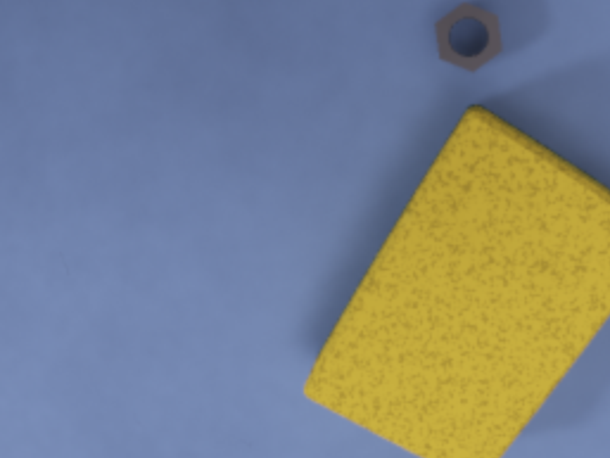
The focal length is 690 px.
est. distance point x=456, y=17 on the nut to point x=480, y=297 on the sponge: 8.6 cm
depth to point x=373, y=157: 22.7 cm
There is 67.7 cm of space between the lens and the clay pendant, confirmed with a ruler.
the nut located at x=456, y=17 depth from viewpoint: 20 cm
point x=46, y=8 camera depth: 23.9 cm
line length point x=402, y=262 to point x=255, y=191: 6.2 cm
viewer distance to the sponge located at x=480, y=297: 20.4 cm
